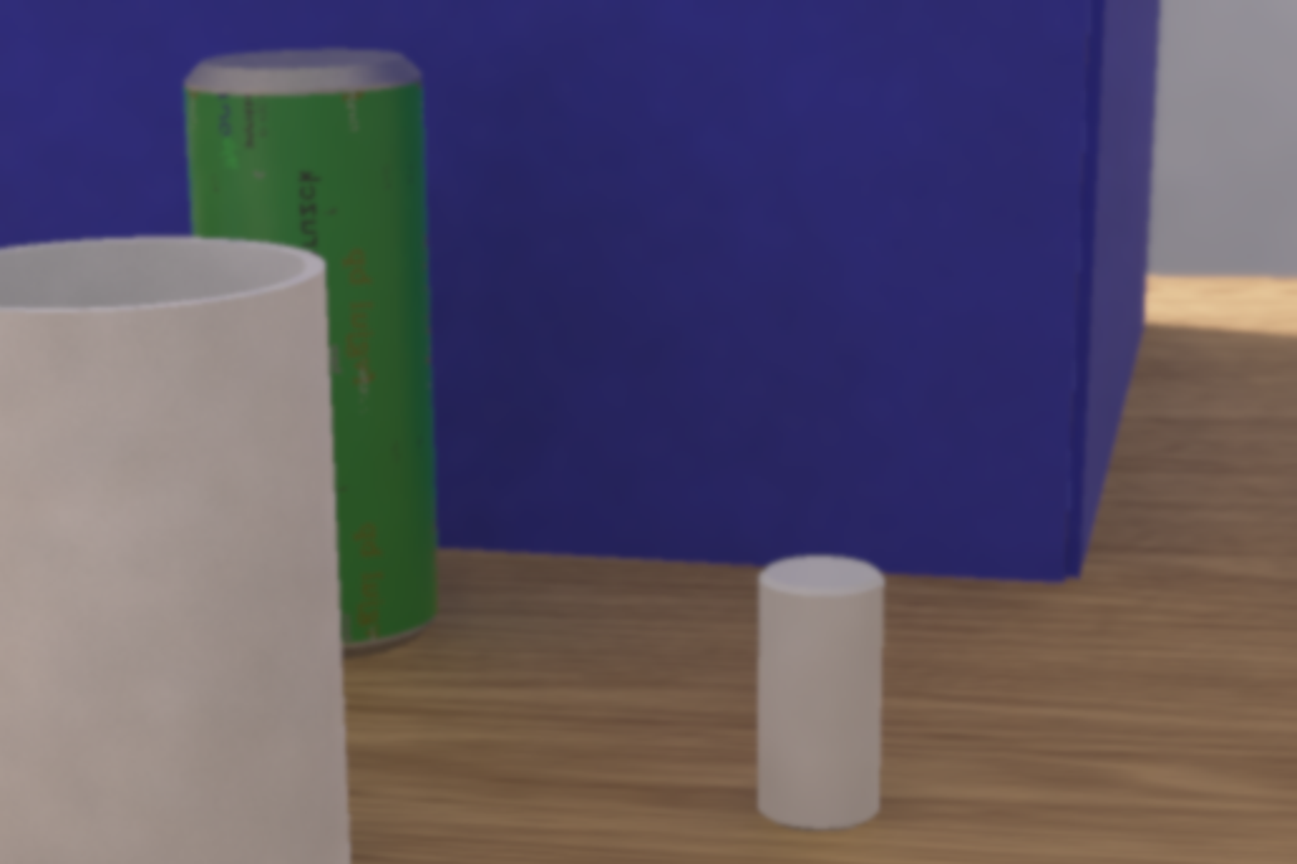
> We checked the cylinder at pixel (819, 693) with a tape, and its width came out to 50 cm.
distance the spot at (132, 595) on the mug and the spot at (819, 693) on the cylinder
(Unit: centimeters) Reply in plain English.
It's about 13.6 cm.
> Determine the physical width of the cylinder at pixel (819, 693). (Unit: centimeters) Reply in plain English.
That 50 cm doesn't fit this picture. I'd estimate 2.3 cm.
